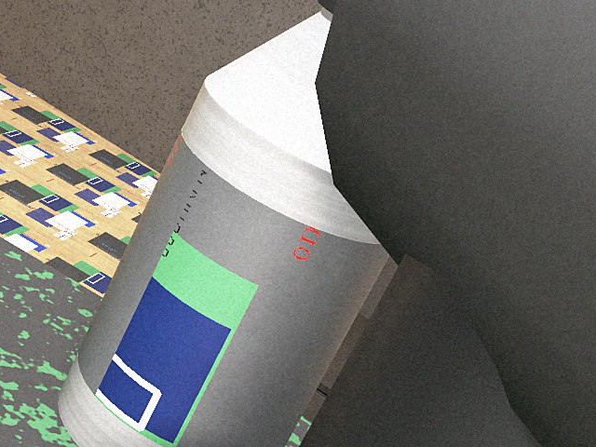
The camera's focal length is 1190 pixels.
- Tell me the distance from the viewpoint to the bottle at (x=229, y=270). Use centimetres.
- 29.3 cm
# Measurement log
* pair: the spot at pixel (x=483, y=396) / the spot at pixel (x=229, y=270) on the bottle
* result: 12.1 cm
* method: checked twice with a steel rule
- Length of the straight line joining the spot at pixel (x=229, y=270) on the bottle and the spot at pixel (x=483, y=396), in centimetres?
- 12.1 cm
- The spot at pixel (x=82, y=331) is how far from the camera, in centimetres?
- 37.5 cm
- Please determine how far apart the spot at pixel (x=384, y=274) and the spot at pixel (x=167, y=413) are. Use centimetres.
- 134.8 cm
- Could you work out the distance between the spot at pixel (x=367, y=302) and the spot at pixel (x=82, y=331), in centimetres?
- 129.5 cm
